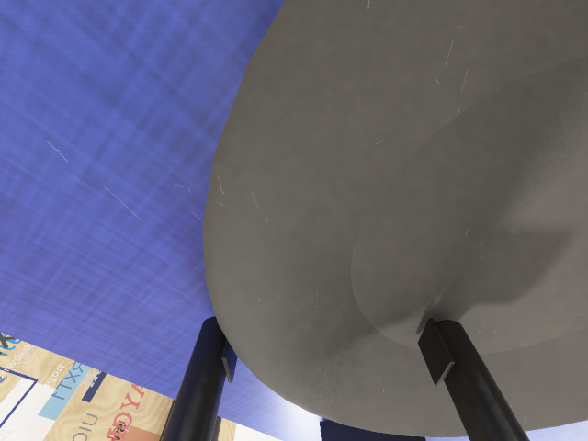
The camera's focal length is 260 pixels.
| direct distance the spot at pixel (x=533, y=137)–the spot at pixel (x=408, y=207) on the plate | 3.6 cm |
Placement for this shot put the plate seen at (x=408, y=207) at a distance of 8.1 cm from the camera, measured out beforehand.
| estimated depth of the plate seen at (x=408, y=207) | 8.1 cm |
